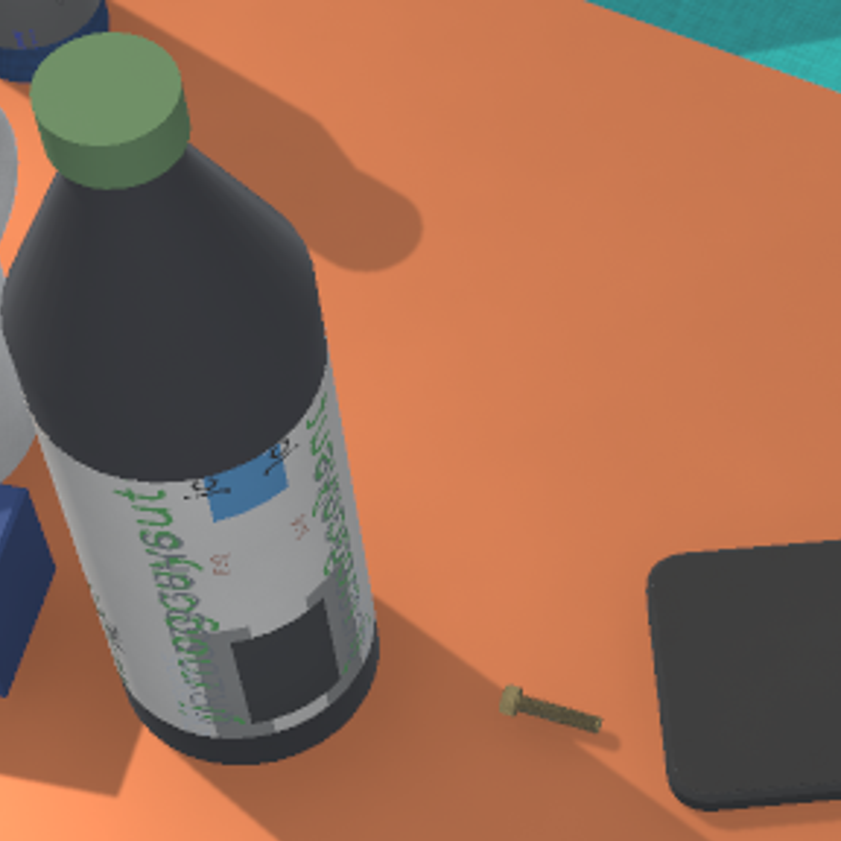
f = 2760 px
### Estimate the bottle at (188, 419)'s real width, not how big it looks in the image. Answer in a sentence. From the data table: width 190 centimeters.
190 centimeters can't be right. It looks like about 6.7 centimeters.

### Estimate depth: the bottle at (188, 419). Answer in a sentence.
It's 59.3 centimeters away.

